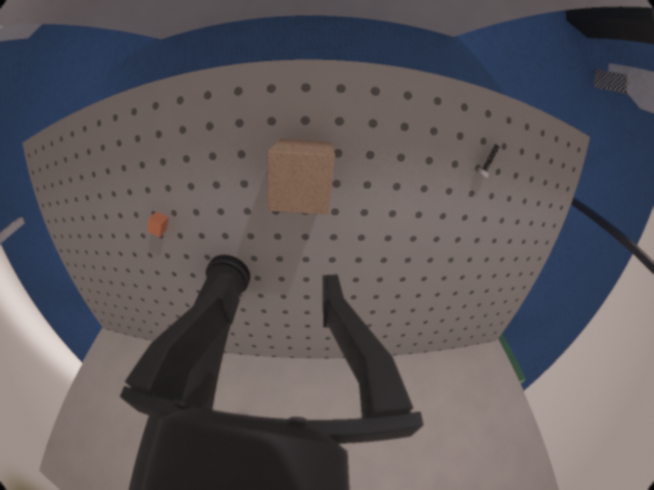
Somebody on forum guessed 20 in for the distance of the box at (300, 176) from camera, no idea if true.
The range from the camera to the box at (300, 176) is 11 in.
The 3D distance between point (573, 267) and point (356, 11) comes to 109 in.
